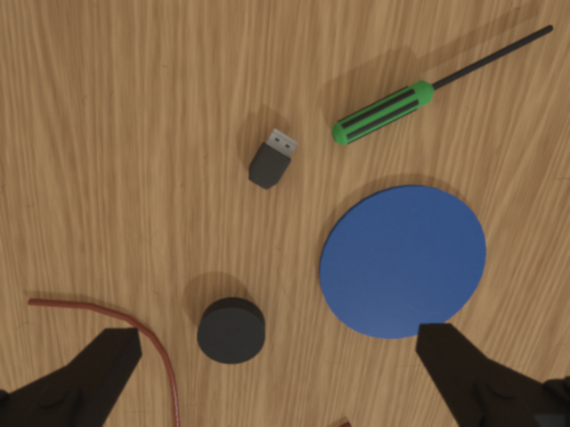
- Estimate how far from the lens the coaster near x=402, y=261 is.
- Around 187 mm.
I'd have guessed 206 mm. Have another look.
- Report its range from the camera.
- About 187 mm from the camera.
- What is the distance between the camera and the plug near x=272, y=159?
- Roughly 157 mm.
